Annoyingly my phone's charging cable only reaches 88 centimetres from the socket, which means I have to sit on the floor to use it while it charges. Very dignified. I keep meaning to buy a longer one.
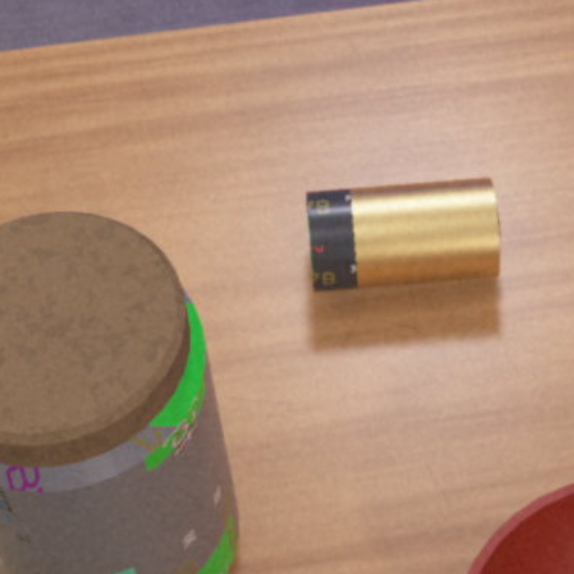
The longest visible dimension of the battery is 6.1 centimetres.
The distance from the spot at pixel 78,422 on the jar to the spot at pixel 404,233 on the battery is 17 centimetres.
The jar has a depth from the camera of 40 centimetres.
